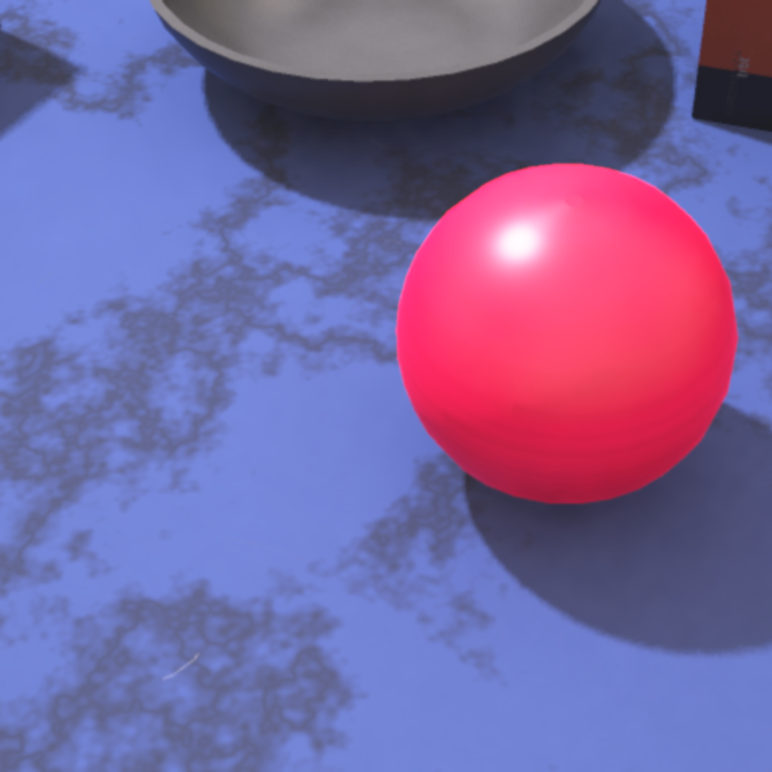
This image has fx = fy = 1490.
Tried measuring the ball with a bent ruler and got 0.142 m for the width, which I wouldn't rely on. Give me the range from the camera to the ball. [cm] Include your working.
Physical size ≈ 6.4 cm
Endpoints: (398, 333), (737, 333)
Size in pixels = 737 − 398 = 339 px
Distance = focal length × physical size ÷ size in pixels = 1490 × 6.4 ÷ 339 = 28.1 cm
